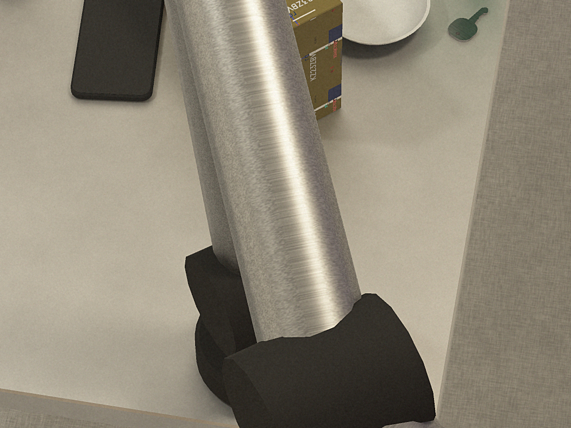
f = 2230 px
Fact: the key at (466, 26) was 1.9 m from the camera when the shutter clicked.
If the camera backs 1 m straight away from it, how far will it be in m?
2.9 m
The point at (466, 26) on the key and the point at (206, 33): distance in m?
about 0.68 m
